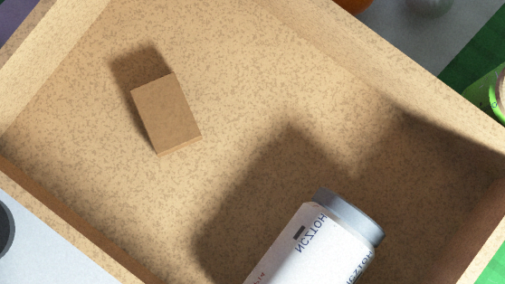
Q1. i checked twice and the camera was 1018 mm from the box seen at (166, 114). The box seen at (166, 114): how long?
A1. approx. 82 mm

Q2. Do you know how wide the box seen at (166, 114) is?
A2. approx. 55 mm

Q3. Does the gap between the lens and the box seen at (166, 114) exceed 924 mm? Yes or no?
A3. yes

